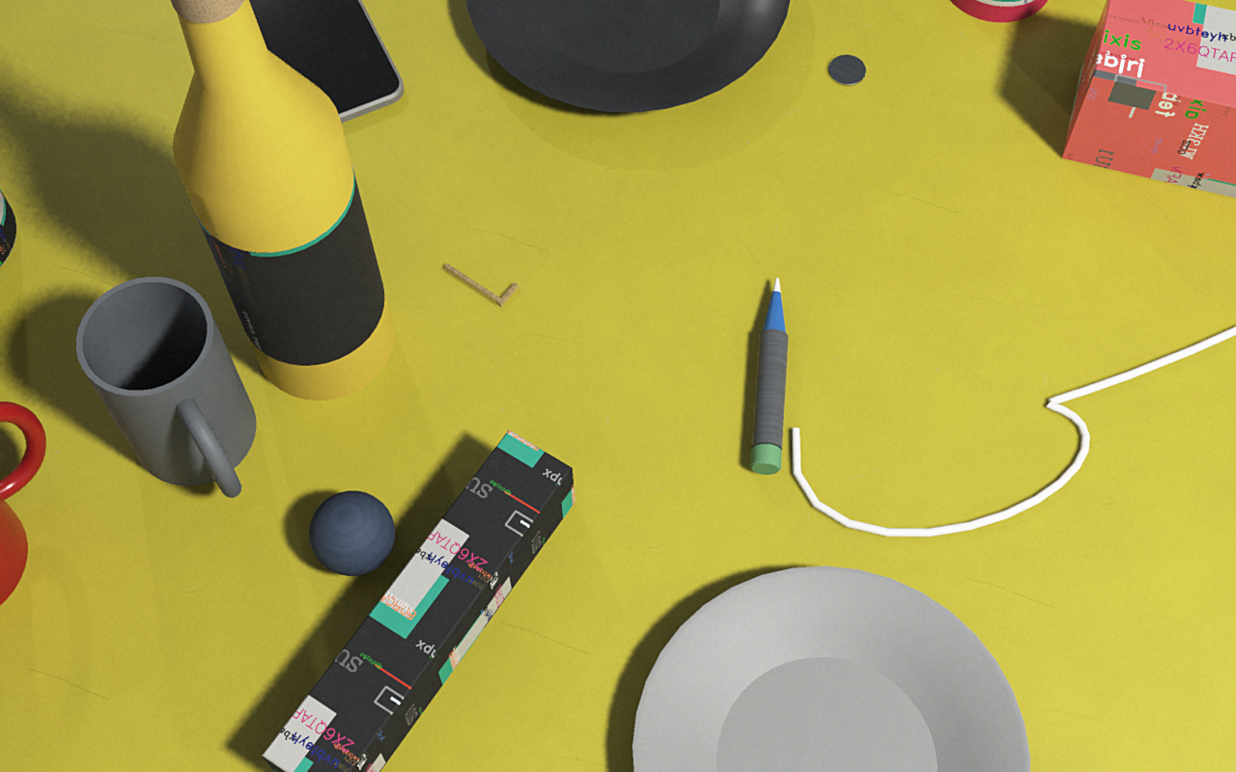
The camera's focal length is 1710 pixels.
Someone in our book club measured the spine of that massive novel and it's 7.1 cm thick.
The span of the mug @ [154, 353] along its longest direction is 11.4 cm.
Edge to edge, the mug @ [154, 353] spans 6.3 cm.
